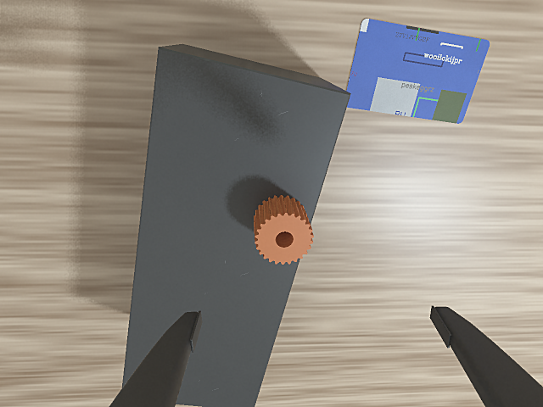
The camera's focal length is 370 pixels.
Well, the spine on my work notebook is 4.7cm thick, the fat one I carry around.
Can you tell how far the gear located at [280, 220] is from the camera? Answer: ~17.3cm
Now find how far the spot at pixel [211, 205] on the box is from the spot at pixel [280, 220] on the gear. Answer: ~4cm
